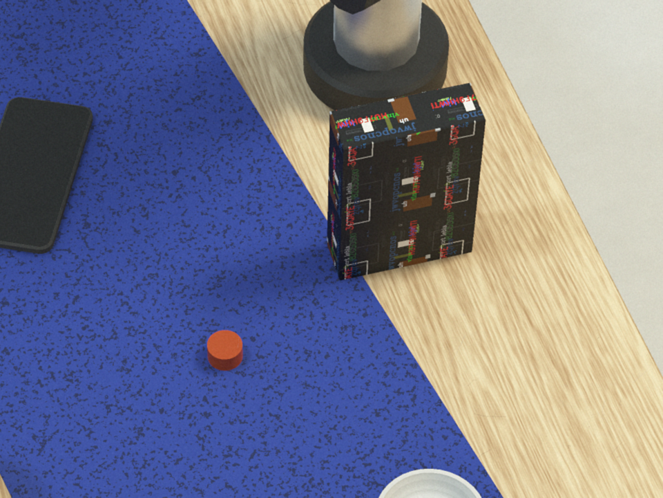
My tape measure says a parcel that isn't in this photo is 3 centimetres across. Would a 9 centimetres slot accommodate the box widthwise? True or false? False.
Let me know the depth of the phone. Approx. 178 centimetres.
